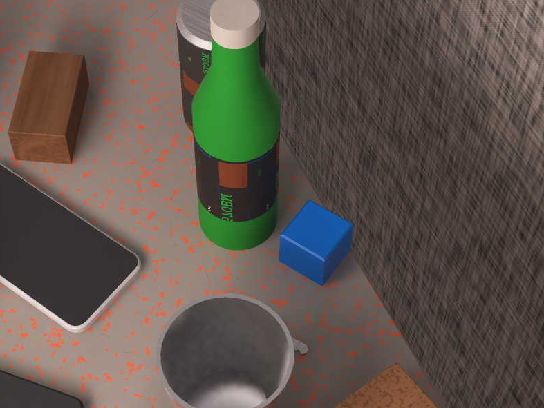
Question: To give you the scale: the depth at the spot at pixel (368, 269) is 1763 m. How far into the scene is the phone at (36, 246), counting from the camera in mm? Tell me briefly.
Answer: Roughly 911 mm from the viewpoint.

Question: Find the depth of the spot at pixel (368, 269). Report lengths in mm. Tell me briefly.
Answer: 1763 m can't be right. It looks like about 1763 mm.

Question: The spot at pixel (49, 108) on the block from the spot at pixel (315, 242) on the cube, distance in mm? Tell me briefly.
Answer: About 238 mm, straight-line.

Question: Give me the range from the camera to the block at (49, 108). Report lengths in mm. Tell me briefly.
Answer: I'd estimate 945 mm.

